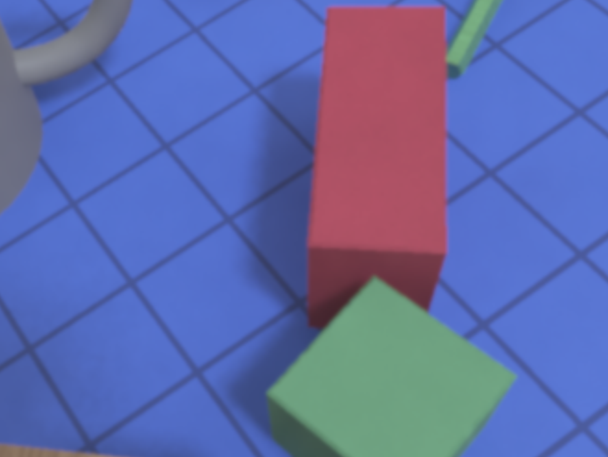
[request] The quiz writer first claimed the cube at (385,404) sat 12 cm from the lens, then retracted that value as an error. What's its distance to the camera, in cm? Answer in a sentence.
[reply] It's roughly 15.2 cm from the lens.
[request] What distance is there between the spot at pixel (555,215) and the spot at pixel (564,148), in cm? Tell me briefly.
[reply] ~2.1 cm
